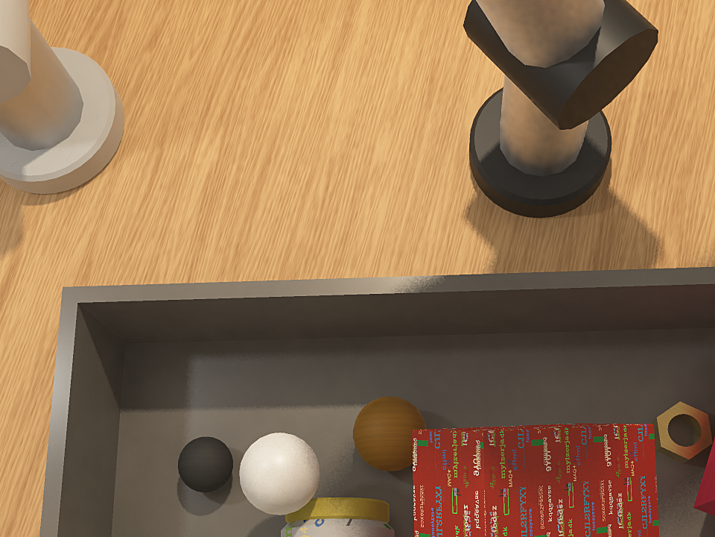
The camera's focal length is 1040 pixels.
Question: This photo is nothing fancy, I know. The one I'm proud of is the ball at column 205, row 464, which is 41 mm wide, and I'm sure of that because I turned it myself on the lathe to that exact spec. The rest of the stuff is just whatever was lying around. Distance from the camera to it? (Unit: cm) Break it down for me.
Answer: Physical size: about 4.1 cm (from the question)
Edge pixels: (178, 464), (232, 464)
Apparent size = 232 - 178 = 54 px
Depth = focal length * physical size / apparent size = 1040 * 4.1 / 54 = 79.0 cm
